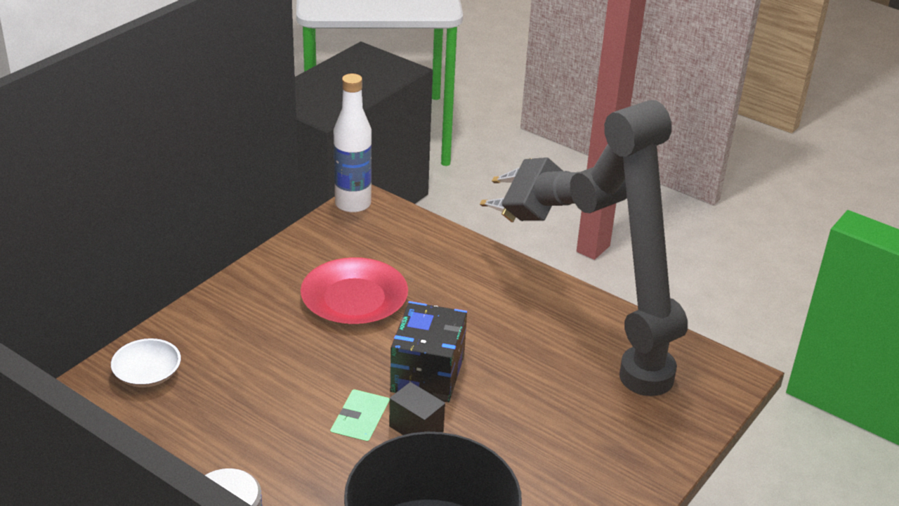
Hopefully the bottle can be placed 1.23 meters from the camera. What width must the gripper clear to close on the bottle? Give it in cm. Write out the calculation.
Distance: about 196.8 cm
Endpoints: (333, 143), (371, 143)
Span in pixels = 371 - 333 = 38 px
Focal length: about 1230 px
Physical span = distance * span in pixels / focal length = 196.8 * 38 / 1230 = 6.1 cm
